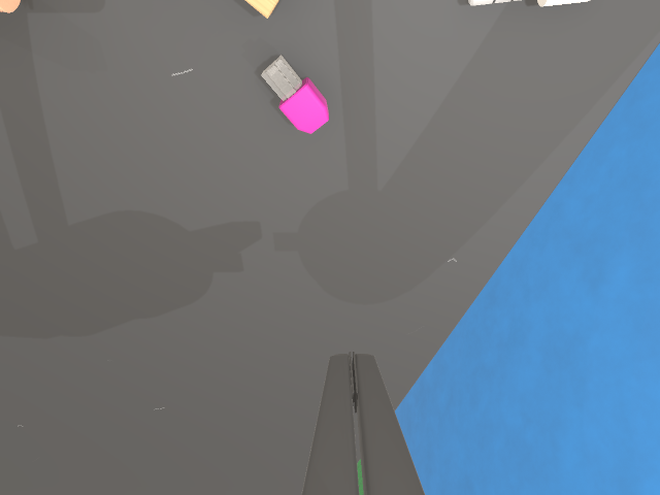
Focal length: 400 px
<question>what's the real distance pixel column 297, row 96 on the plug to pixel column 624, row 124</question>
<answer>0.6 m</answer>
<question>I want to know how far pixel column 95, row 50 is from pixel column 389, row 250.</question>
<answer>0.187 m</answer>
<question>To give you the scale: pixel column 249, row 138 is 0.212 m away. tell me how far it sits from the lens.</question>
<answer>0.212 m</answer>
